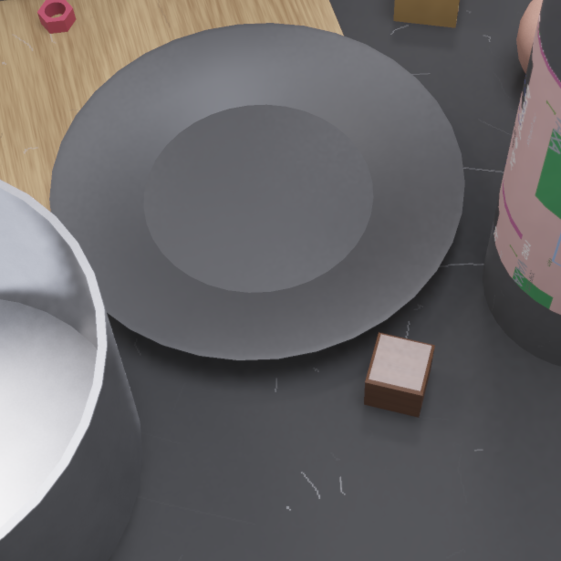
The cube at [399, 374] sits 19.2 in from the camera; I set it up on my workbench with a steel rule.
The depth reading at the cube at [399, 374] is 19.2 in.
